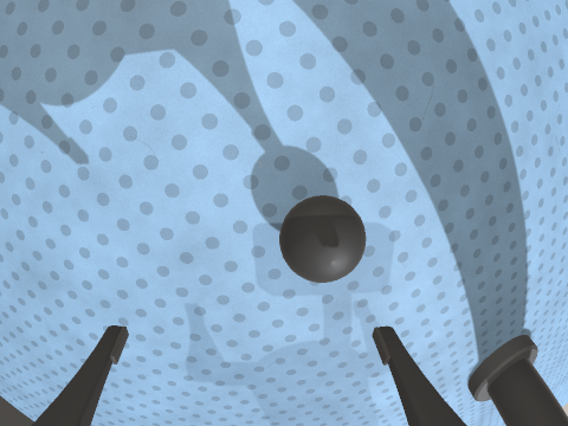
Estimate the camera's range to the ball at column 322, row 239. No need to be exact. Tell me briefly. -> Around 12 cm.
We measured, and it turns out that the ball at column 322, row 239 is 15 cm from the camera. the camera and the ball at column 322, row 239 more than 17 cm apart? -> No.
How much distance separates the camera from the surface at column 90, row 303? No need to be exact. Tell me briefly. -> The depth is 21 cm.
